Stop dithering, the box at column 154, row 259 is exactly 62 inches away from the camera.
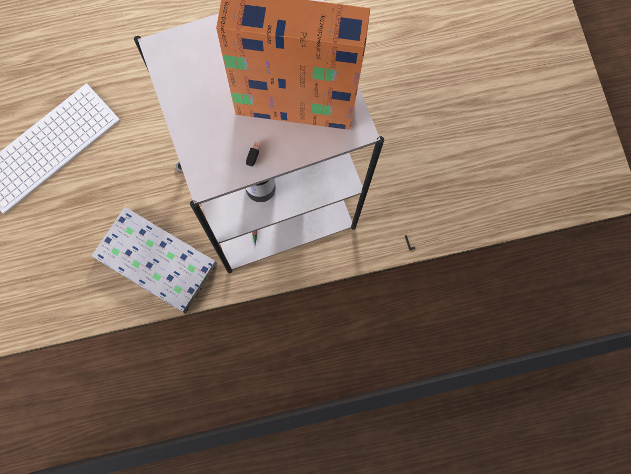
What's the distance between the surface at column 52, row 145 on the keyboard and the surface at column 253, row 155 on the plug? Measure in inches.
31

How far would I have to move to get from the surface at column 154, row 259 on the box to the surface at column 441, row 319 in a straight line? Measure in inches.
38

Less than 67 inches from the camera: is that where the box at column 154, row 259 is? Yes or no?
Yes

